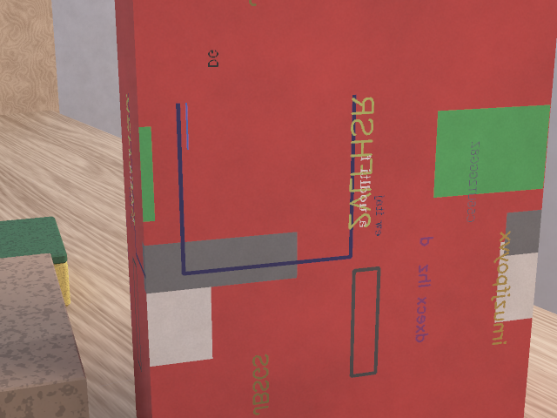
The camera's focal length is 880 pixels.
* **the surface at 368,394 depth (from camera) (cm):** 38.1
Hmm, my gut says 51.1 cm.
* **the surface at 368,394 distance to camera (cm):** 38.1
